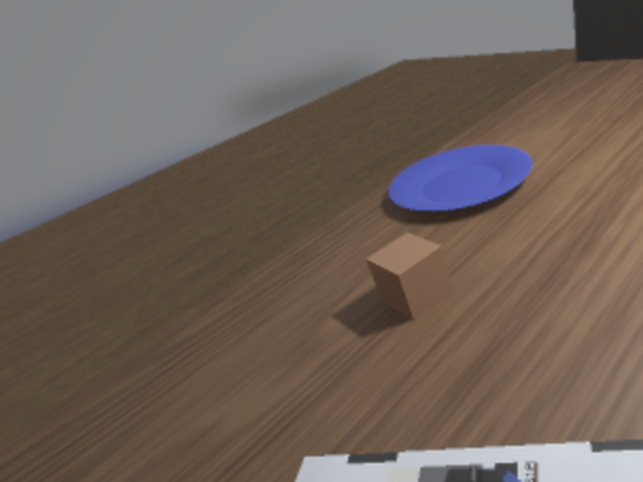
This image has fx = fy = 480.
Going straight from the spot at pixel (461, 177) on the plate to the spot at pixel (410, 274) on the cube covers 231 mm.
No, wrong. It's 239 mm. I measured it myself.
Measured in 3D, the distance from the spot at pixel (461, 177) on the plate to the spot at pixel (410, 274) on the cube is 239 mm.
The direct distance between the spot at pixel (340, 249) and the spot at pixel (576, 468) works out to 336 mm.
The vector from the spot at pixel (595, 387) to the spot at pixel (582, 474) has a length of 72 mm.
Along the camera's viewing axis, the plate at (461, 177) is 537 mm out.
